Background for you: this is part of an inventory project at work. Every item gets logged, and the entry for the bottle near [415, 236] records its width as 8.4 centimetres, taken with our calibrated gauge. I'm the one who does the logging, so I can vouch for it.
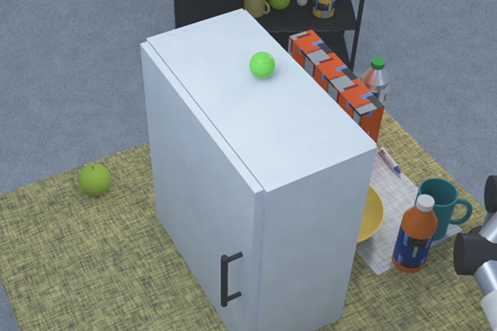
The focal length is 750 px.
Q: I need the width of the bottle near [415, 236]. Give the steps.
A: True size ~ 8.4 cm (from the question)
No estimate is needed, so the answer is 8.4 cm.
